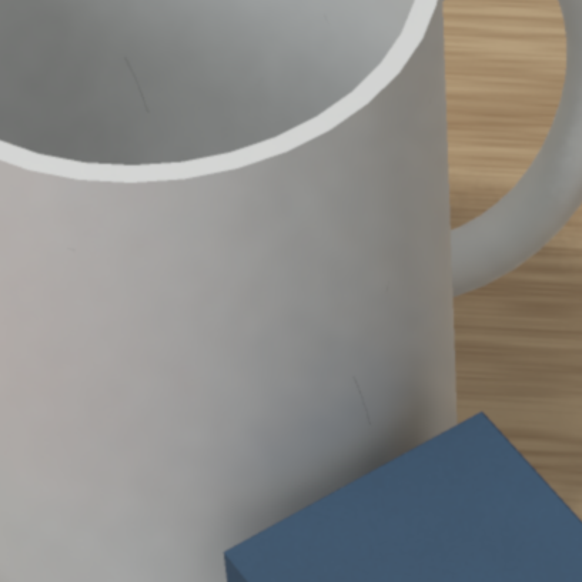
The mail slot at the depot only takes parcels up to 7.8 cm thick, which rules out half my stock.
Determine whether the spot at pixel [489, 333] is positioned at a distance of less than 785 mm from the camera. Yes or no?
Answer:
yes
